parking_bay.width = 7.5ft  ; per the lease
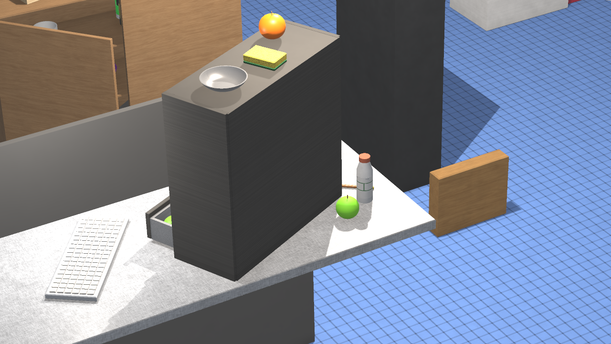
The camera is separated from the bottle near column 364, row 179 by 14ft.
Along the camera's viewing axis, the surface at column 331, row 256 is 13ft out.
